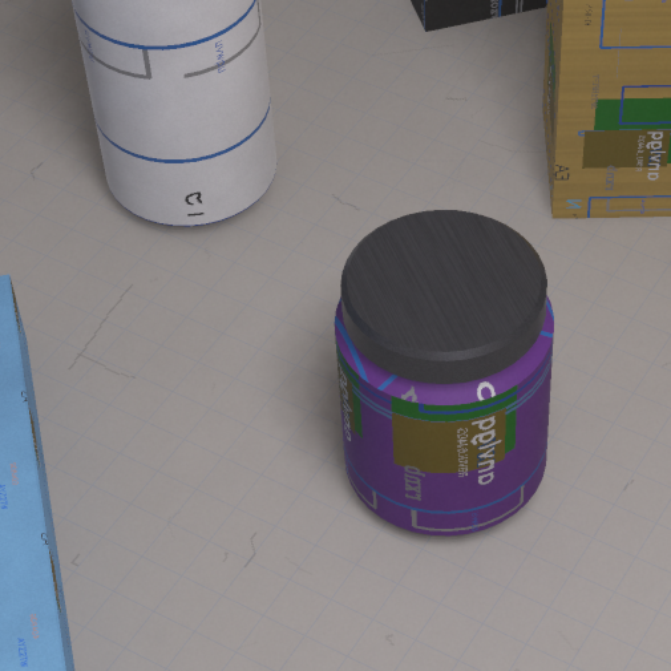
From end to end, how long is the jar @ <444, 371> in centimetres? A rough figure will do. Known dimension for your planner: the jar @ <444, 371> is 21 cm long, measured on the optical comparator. 21
